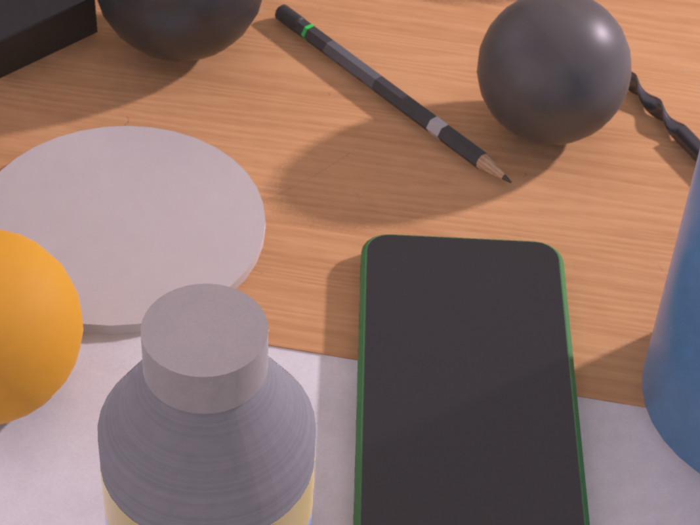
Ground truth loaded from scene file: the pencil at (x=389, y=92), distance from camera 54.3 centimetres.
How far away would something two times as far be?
That would be 108.6 centimetres.
